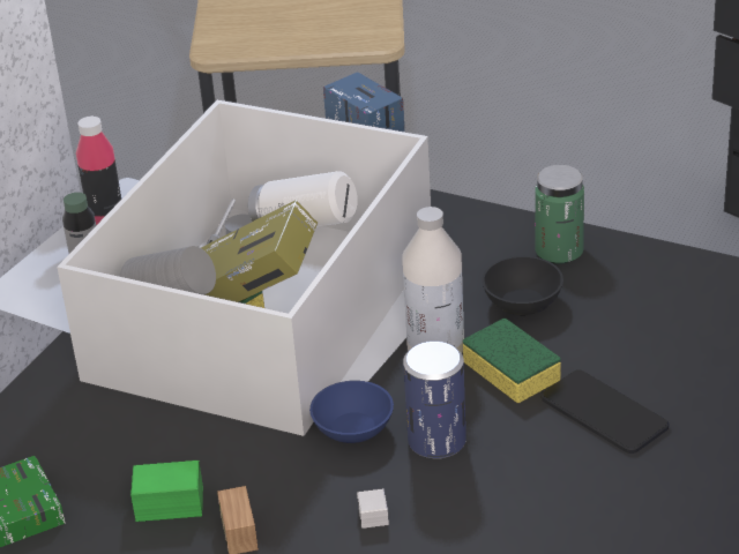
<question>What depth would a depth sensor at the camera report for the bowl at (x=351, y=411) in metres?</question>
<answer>around 2.01 m</answer>
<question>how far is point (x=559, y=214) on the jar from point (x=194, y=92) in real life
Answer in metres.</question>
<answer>around 2.28 m</answer>
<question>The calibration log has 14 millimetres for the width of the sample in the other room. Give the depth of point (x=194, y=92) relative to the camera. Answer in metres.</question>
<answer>around 4.32 m</answer>
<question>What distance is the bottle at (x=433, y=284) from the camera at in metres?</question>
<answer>around 2.01 m</answer>
